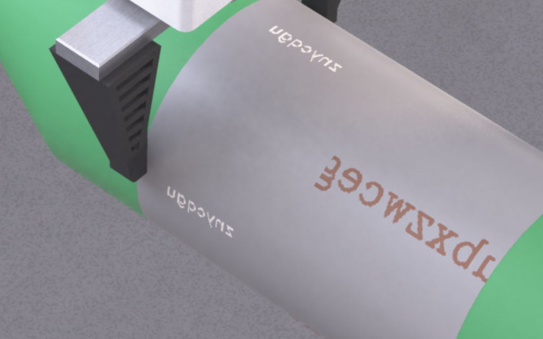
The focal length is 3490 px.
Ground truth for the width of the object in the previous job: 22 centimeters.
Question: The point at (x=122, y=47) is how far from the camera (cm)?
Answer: Approximately 92 centimeters

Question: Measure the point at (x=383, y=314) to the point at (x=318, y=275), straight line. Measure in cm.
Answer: Approximately 2 centimeters

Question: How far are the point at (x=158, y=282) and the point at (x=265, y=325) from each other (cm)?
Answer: Approximately 8 centimeters

